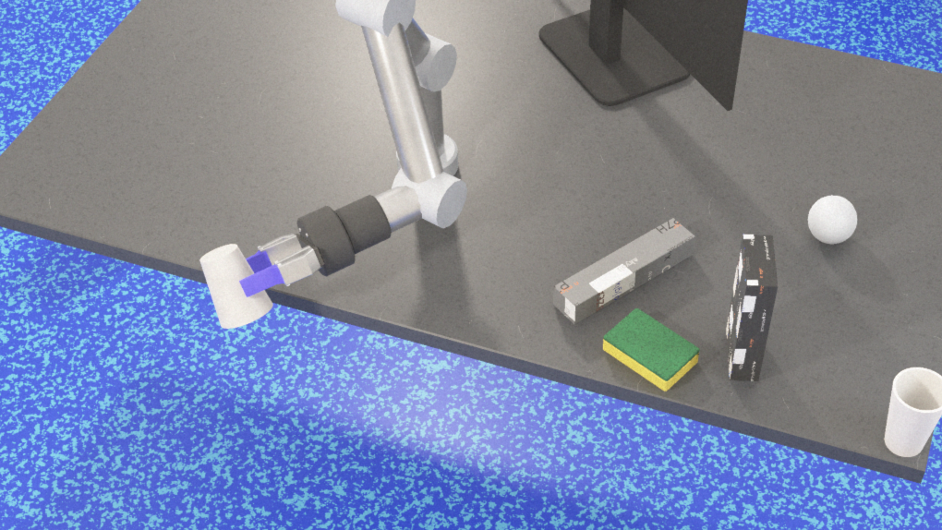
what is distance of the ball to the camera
approximately 1.87 m

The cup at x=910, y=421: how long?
approximately 0.11 m

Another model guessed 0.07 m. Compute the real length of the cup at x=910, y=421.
approximately 0.11 m

